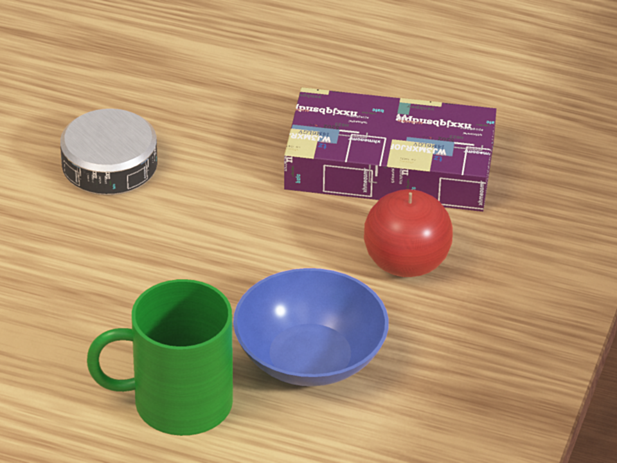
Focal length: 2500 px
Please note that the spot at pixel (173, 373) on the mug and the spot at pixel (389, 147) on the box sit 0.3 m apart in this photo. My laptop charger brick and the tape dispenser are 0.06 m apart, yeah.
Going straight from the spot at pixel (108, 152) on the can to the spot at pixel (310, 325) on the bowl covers 0.2 m.
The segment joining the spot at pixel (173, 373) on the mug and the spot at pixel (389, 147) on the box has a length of 0.3 m.
